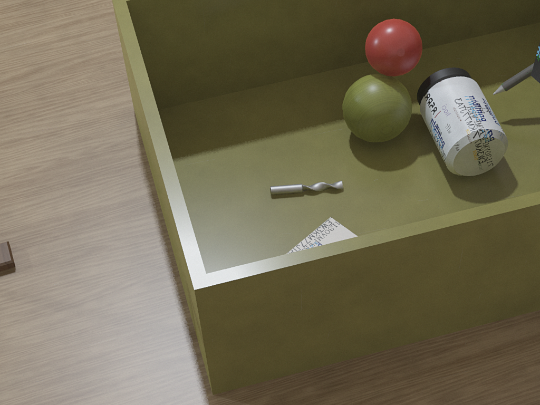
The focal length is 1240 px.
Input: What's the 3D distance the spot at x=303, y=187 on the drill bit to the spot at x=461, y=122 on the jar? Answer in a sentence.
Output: Measured in 3D, the distance from the spot at x=303, y=187 on the drill bit to the spot at x=461, y=122 on the jar is 0.18 metres.
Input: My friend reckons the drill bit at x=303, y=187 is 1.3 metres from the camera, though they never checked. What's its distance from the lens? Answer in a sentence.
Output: The range from the camera to the drill bit at x=303, y=187 is 1.33 metres.
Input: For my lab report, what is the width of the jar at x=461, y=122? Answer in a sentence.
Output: The true width of the jar at x=461, y=122 is 0.07 metres.
